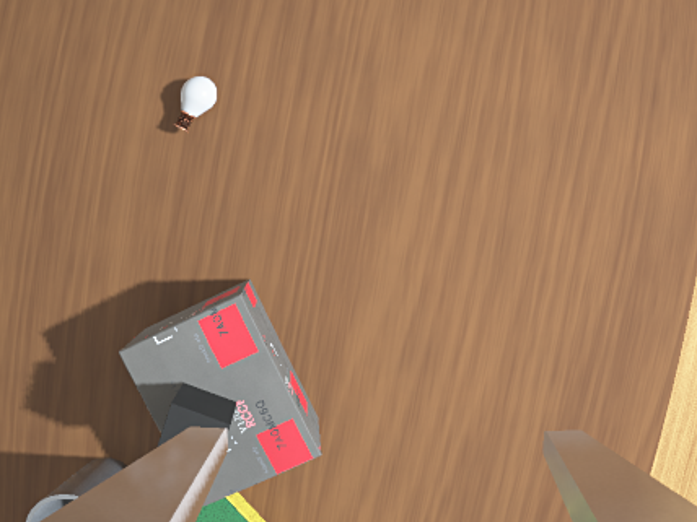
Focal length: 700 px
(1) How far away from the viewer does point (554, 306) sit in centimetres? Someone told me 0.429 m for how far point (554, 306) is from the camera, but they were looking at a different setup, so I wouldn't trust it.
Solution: 51.5
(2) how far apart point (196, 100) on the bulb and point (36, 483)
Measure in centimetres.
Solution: 32
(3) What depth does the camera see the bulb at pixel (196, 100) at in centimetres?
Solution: 46
